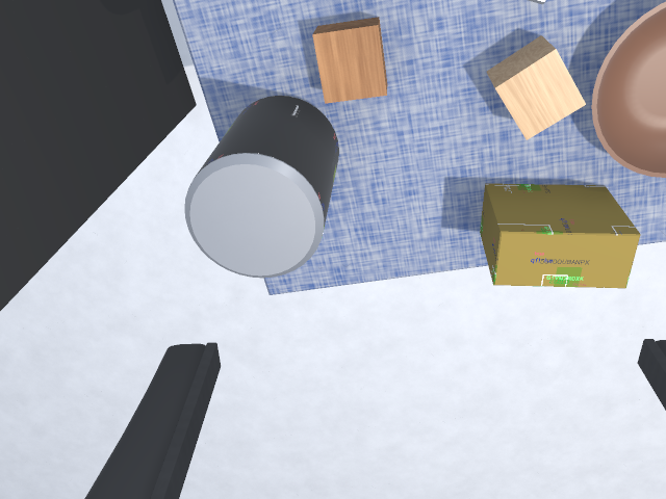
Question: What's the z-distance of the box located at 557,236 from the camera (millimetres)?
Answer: 347 mm

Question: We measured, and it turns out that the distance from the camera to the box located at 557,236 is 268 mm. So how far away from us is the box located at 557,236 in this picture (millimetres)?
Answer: 268 mm

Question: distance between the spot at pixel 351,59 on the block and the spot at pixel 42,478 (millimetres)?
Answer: 1375 mm

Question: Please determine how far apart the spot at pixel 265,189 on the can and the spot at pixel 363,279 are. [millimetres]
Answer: 133 mm

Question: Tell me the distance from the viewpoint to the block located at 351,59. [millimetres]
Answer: 270 mm

